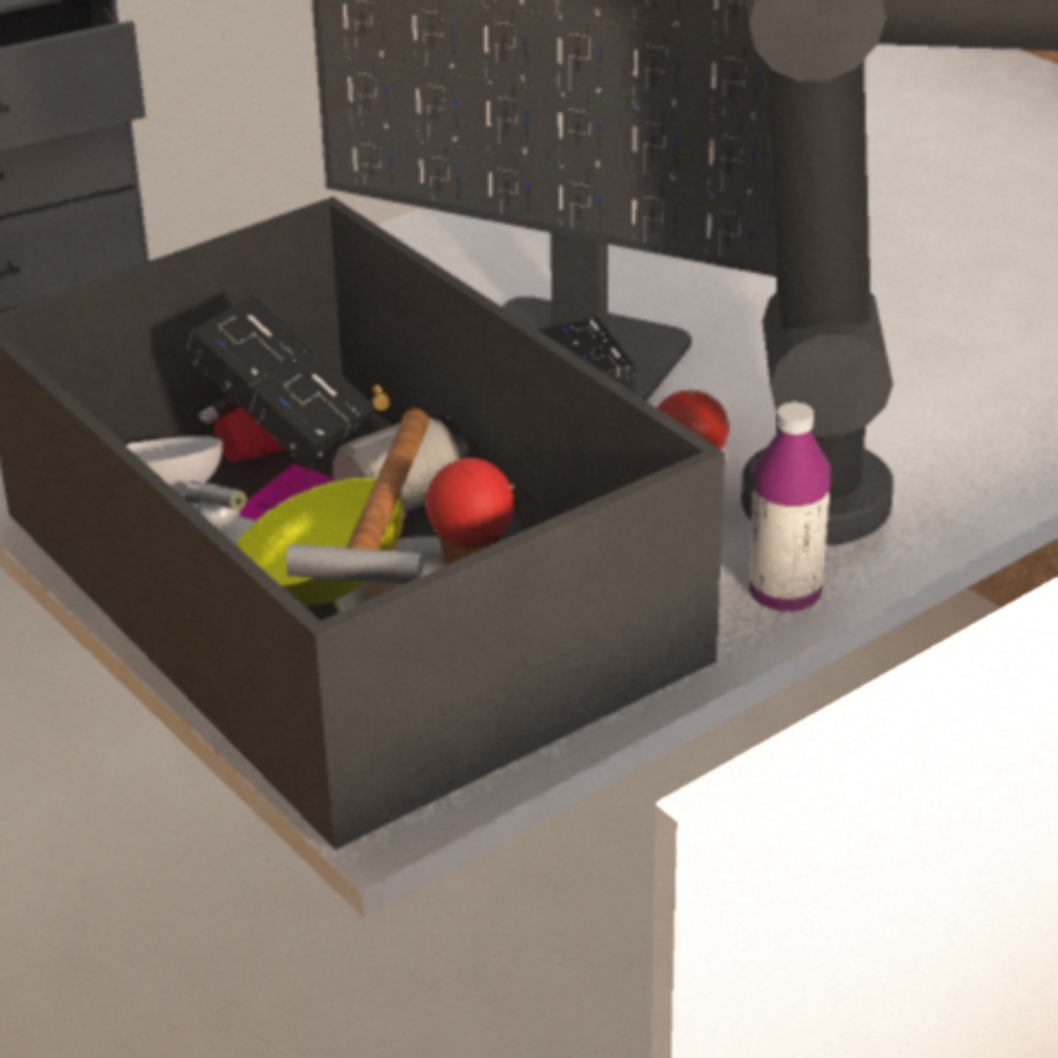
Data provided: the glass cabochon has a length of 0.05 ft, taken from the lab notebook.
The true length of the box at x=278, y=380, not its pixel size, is 0.6 ft.
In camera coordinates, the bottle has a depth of 6.6 ft.
